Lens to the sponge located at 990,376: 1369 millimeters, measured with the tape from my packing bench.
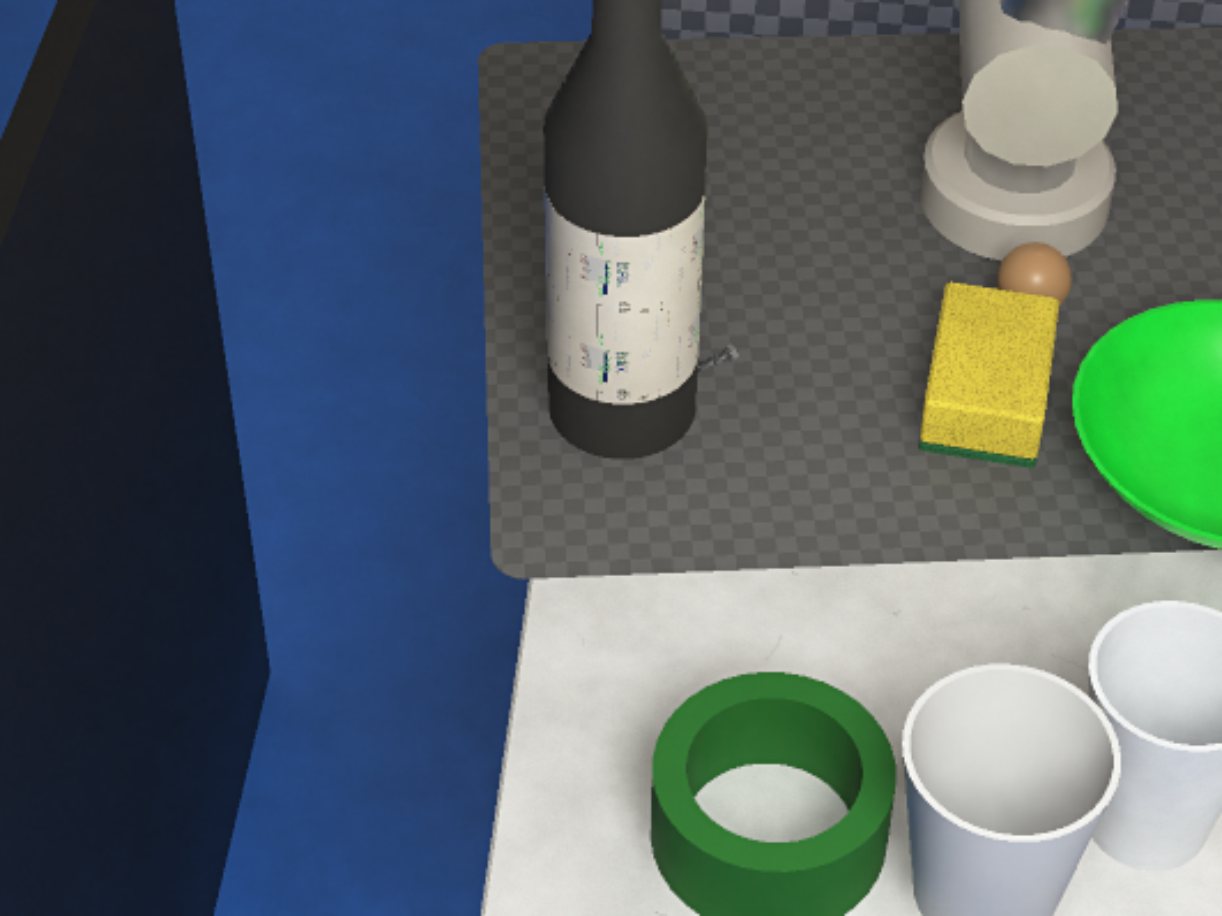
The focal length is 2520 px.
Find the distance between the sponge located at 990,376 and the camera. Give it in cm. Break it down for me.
Depth = 136.9 cm, as given
So the depth is 136.9 cm.
